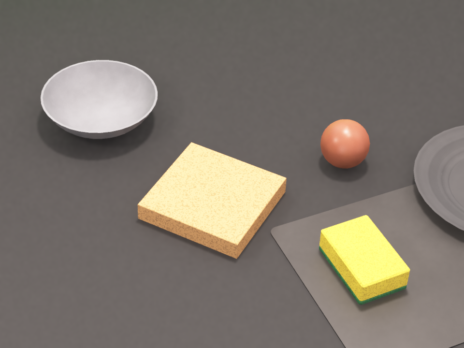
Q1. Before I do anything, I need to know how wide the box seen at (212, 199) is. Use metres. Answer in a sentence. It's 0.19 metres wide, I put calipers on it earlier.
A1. The box seen at (212, 199) measures 0.19 metres across.

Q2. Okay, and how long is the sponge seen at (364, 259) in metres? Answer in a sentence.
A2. The true length of the sponge seen at (364, 259), not its pixel size, is 0.14 metres.

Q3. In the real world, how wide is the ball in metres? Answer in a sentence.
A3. The ball measures 0.08 metres across.

